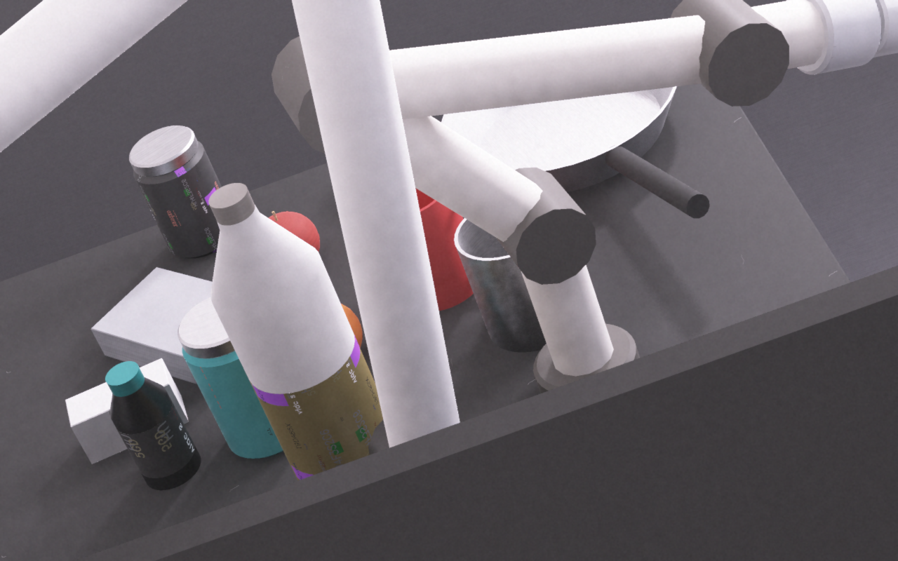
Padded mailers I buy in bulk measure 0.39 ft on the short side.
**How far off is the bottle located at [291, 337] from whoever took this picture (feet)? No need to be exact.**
5

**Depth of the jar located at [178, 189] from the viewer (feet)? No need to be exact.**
6

